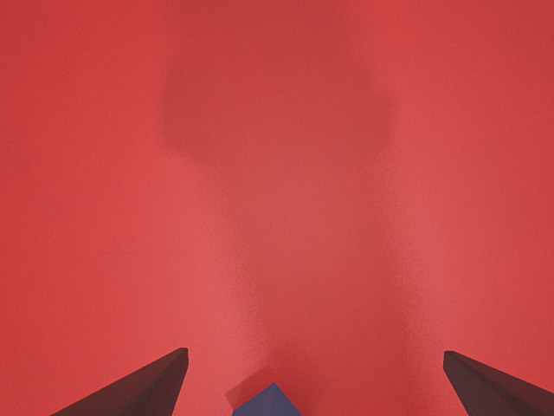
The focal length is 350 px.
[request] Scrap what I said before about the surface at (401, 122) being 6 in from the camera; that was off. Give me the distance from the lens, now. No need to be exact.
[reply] 9 in
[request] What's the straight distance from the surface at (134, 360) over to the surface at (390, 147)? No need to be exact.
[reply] 9 in
